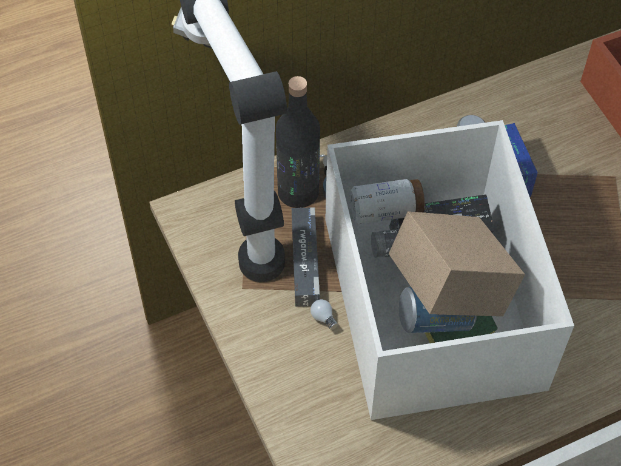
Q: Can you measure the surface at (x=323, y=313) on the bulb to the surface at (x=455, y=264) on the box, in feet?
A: Approx. 1 foot
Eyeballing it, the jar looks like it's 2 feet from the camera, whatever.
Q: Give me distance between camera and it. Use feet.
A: Approx. 6 feet
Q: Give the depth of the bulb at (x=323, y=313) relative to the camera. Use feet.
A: Approx. 6 feet
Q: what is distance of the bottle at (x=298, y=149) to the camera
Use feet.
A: Approx. 7 feet
